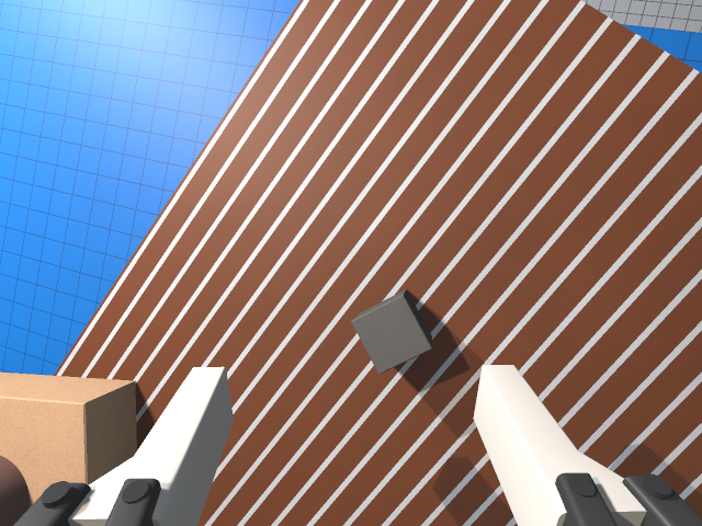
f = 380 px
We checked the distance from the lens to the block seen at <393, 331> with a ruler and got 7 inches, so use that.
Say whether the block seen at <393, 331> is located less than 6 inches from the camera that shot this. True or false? False.
